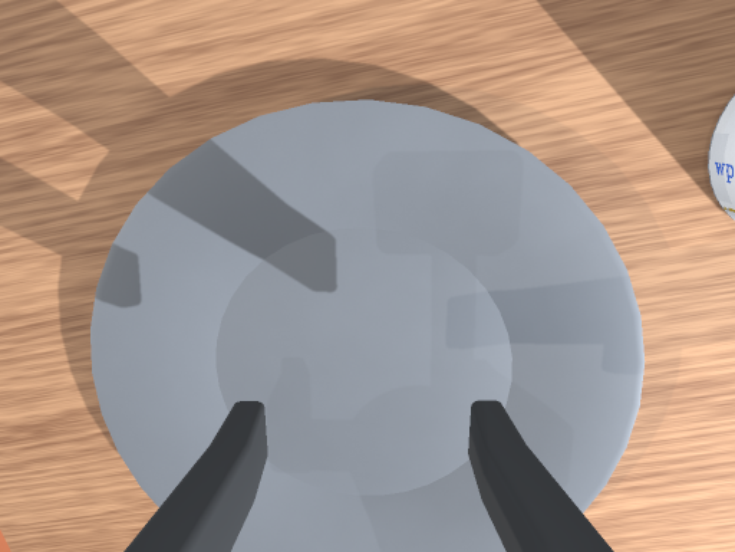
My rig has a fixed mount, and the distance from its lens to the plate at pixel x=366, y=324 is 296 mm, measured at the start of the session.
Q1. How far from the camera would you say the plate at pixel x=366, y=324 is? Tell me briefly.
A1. Based on your figure, 296 mm.

